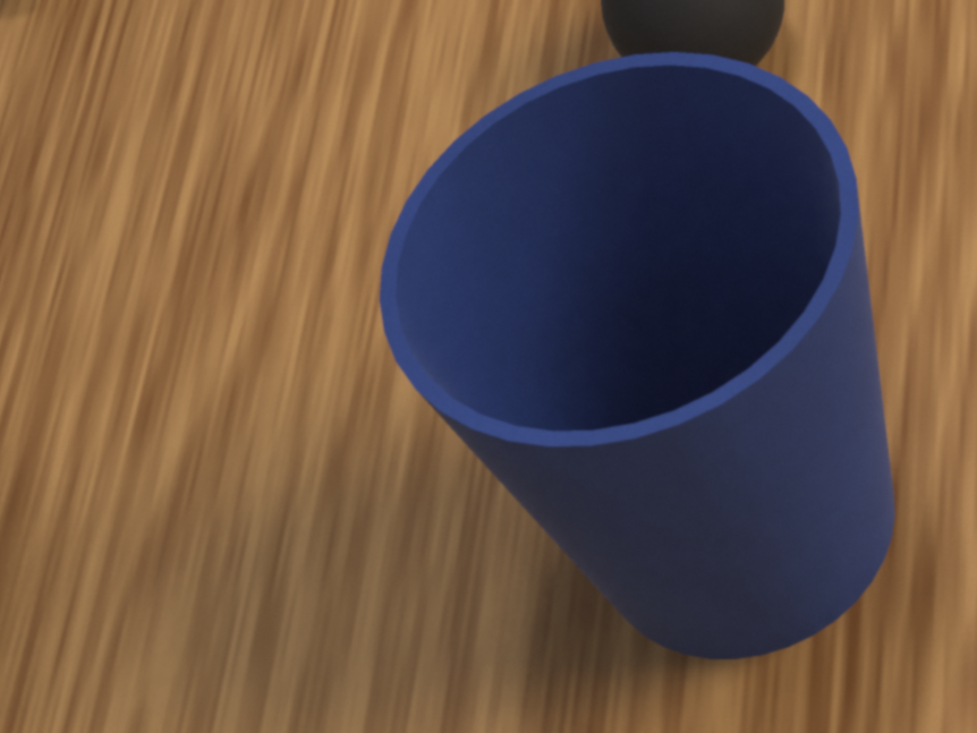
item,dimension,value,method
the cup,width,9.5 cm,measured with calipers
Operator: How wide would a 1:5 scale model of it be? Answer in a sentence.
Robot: That would be 1.9 cm.
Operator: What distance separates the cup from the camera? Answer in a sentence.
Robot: Measured from the camera, the cup is 64.5 cm away.
